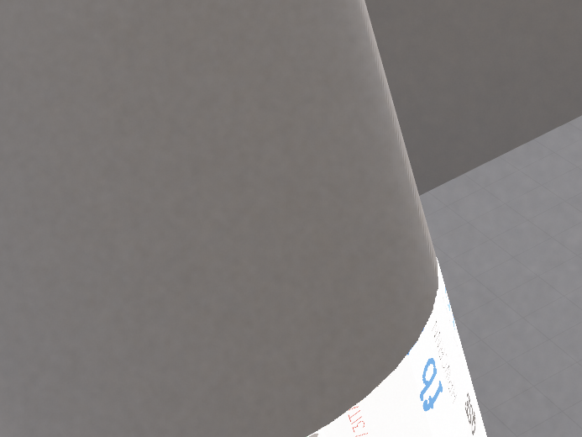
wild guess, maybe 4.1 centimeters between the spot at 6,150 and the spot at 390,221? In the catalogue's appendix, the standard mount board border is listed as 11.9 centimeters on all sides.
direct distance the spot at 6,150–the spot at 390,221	6.5 centimeters
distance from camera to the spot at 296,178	22.2 centimeters
